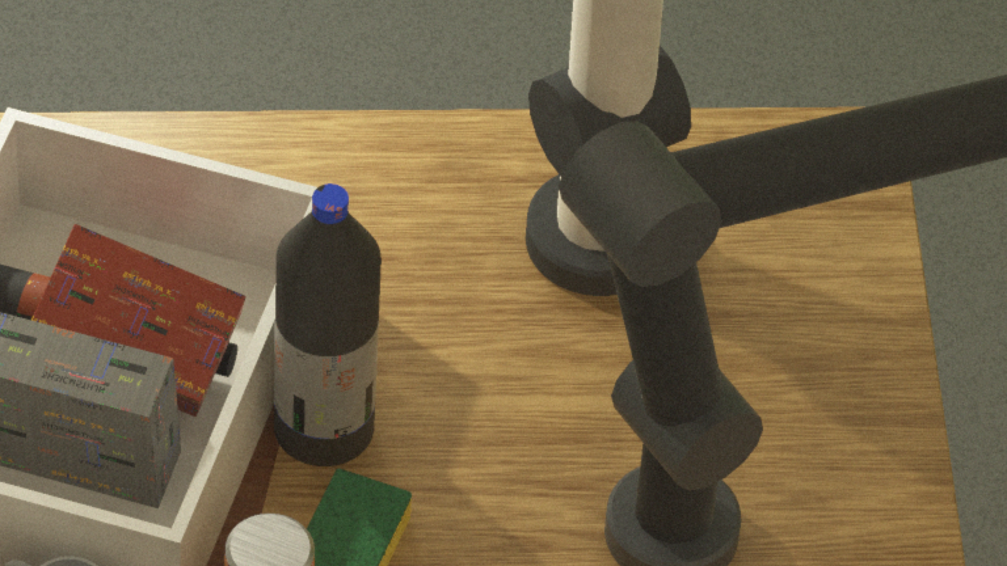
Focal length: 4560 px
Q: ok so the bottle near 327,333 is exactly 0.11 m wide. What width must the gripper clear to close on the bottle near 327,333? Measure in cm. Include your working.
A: True span ≈ 11.0 cm (from the question)
So the width is 11.0 cm.
